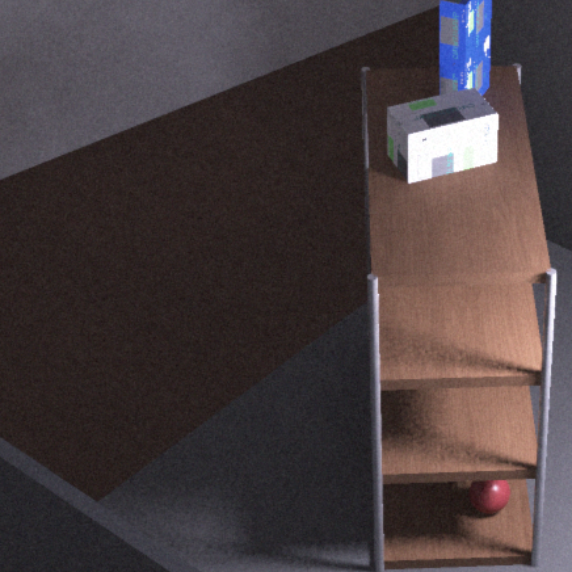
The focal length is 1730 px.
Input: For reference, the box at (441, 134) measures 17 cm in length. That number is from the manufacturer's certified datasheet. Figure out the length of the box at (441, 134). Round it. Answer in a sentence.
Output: The overall length of the box at (441, 134) works out to 17 cm.
